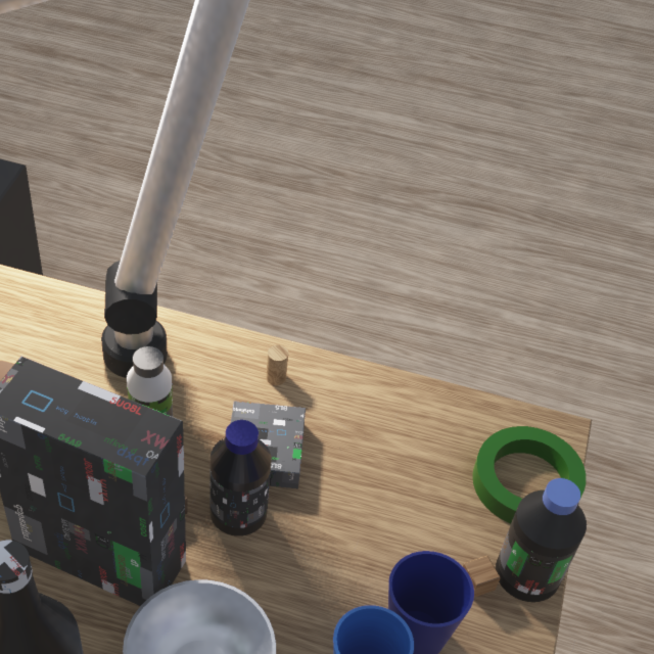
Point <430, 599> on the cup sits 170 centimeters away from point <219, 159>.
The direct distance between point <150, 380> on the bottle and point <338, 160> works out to 159 centimeters.
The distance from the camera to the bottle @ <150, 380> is 102 centimeters.
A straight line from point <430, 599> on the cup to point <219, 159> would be 170 centimeters long.
